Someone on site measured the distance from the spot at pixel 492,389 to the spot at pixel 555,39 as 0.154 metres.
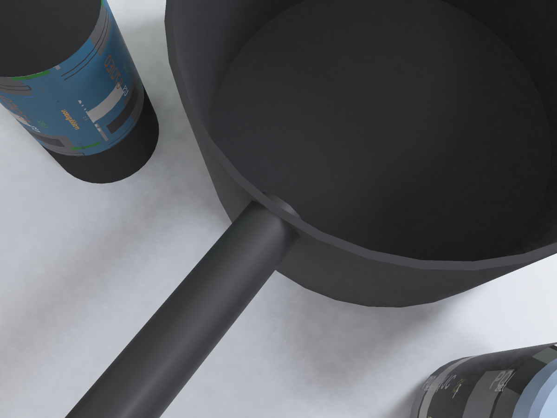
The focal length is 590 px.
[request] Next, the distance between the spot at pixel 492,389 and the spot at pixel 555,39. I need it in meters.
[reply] 0.154
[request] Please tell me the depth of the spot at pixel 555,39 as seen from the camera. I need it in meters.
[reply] 0.234
